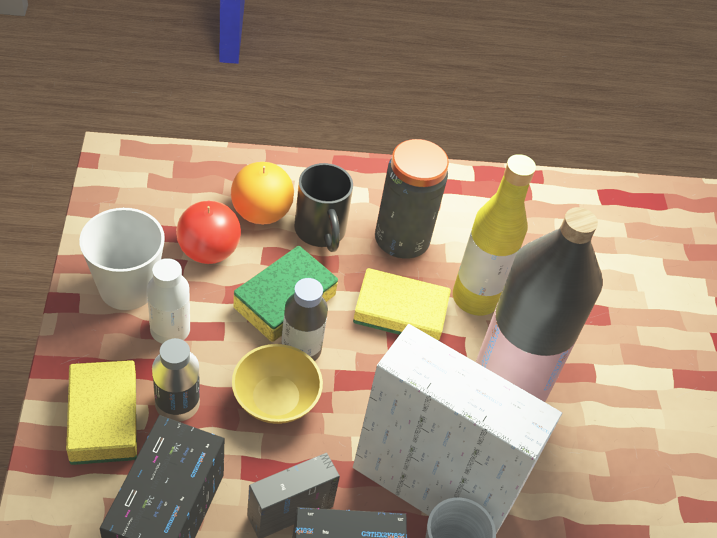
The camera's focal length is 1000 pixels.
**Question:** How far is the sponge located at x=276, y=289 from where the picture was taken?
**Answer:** 116.5 centimeters

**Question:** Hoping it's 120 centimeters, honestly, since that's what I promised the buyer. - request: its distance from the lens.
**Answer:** 116.5 centimeters

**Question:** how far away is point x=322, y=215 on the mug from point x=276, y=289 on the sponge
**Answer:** 11.1 centimeters

